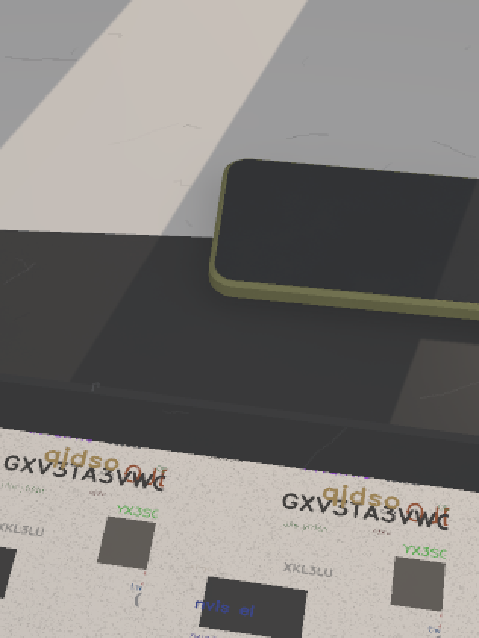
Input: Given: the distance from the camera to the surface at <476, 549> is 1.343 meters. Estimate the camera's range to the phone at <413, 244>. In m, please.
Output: 0.598 meters
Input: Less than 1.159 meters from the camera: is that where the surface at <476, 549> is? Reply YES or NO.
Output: NO
